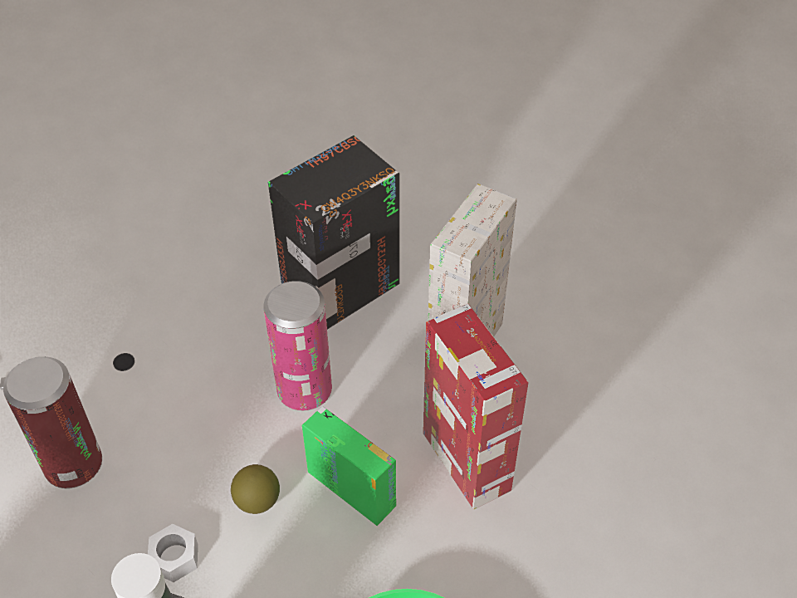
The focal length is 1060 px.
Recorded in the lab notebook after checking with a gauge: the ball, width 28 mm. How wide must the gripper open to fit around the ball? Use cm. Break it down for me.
Actual size ≈ 2.8 cm (as stated)
There's nothing to calculate: the width is 2.8 cm.
